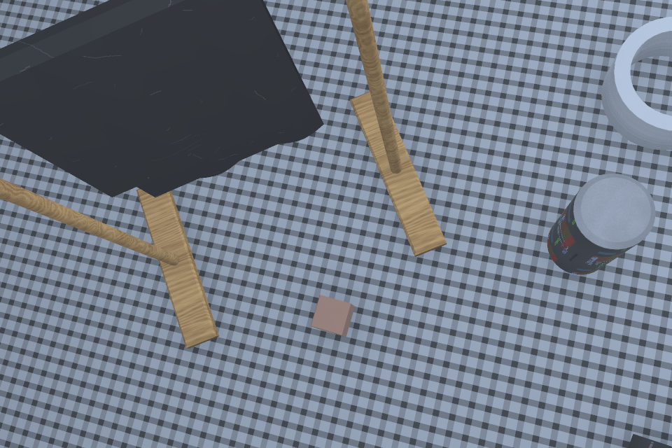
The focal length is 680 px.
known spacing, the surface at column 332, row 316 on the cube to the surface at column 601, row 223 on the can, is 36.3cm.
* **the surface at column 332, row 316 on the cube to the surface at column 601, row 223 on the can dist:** 36.3cm.
